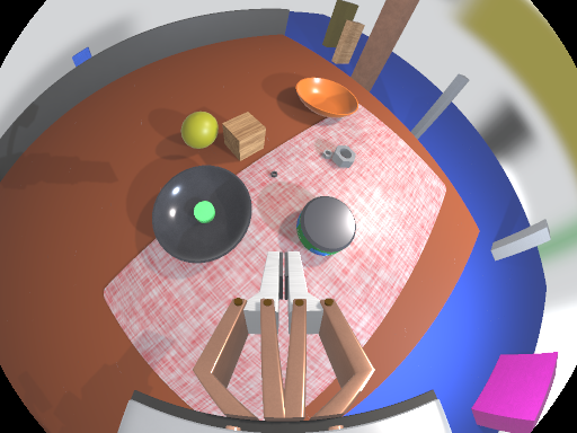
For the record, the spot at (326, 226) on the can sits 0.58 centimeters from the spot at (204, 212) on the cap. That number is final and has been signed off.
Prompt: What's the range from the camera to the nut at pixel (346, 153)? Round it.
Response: 37 centimeters

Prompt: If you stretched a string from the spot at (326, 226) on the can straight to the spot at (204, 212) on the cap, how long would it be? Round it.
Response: That 0.58 centimeters doesn't fit this picture. I'd estimate 17 centimeters.

